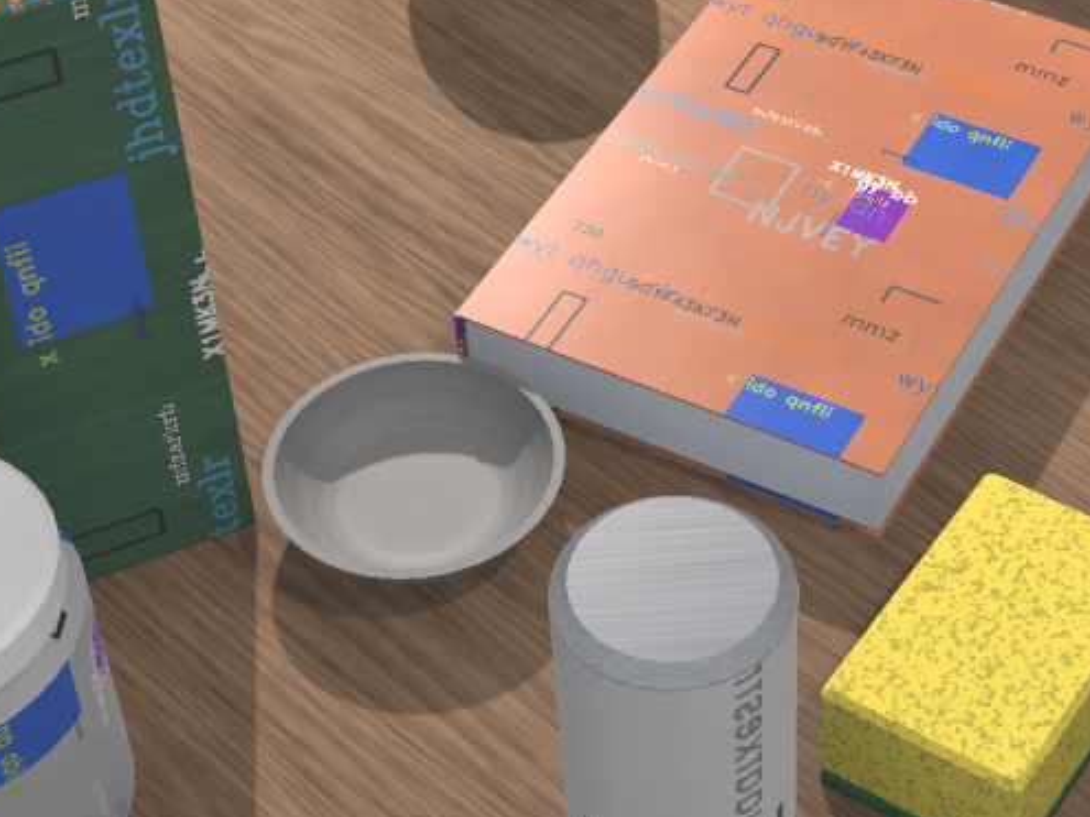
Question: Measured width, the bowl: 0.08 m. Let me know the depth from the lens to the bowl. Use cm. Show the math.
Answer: True size ≈ 8.0 cm (your figure)
Edges: (263, 467), (562, 467)
Size in the image = 562 − 263 = 299 px
Focal length ≈ 2900 px
Distance = focal length × true size / size in the image = 2900 × 8.0 / 299 = 77.6 cm
